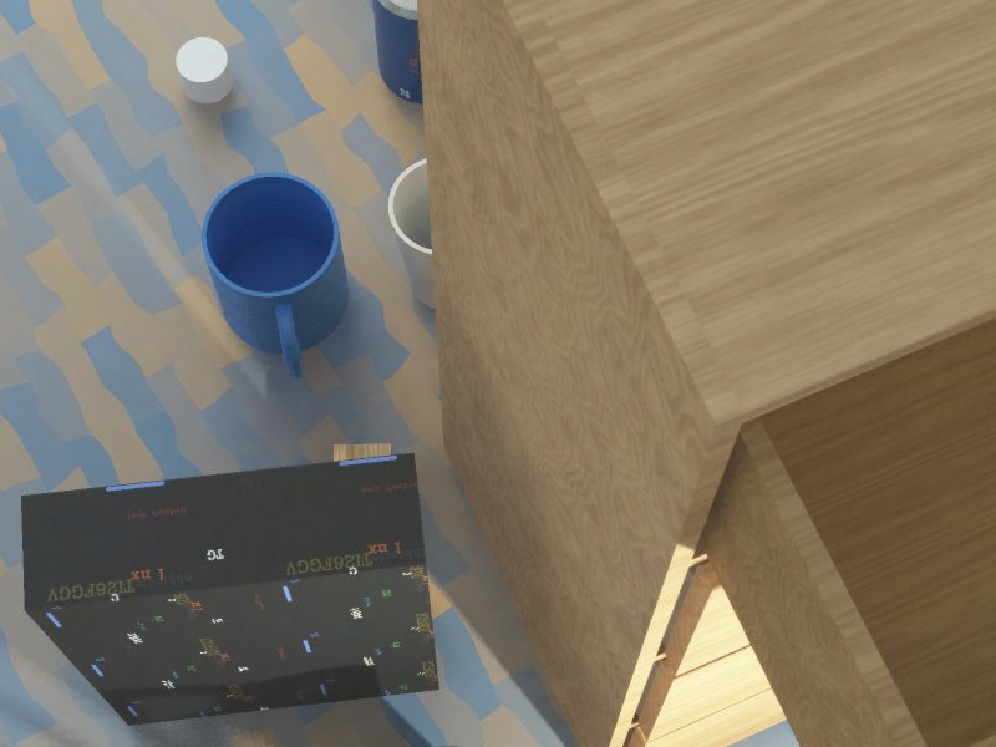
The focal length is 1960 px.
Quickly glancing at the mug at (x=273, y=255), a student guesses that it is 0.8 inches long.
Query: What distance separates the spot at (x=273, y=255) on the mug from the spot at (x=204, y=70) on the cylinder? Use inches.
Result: 5.6 inches
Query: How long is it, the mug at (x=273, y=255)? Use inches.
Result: 4.9 inches
